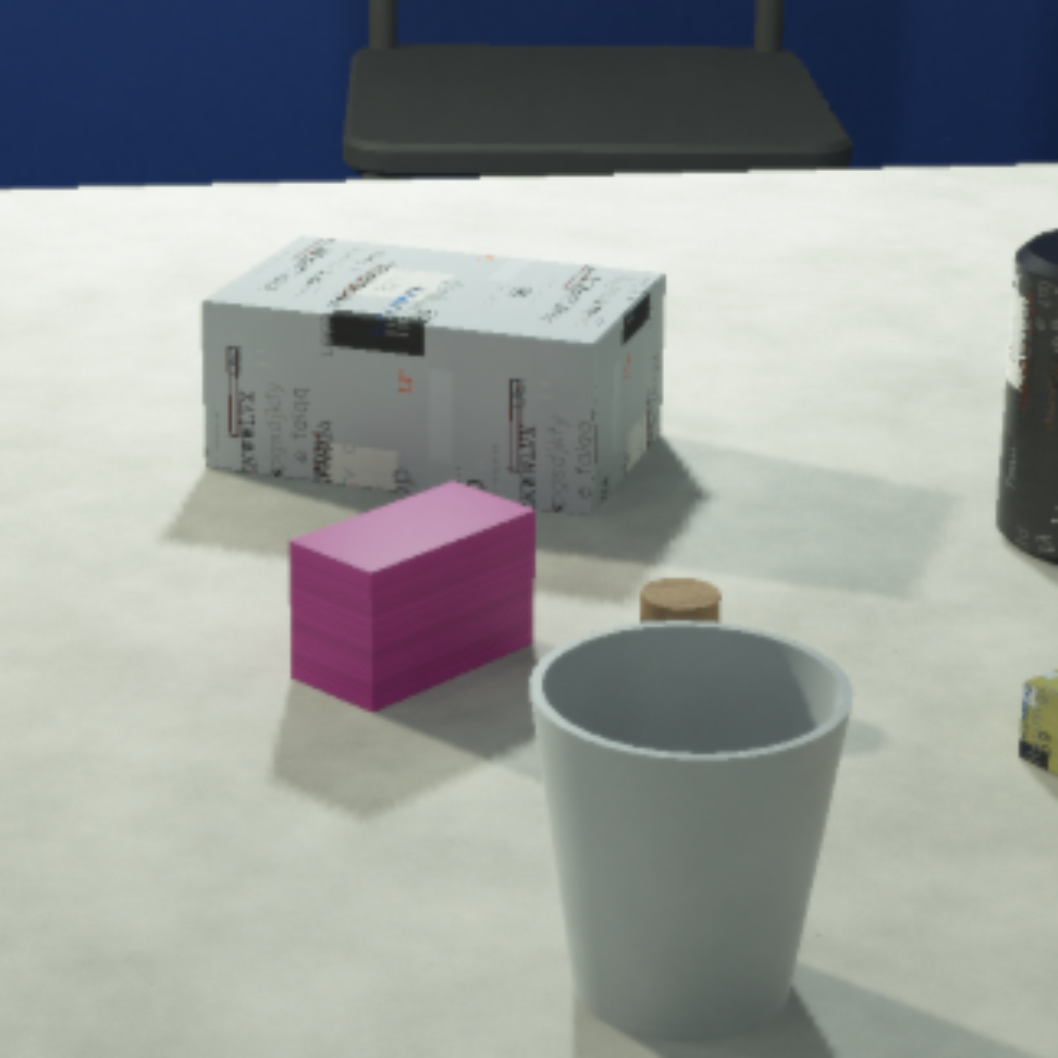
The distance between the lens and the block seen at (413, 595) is 85 cm.
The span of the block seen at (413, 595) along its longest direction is 8 cm.
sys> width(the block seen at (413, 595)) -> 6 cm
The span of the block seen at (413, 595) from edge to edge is 6 cm.
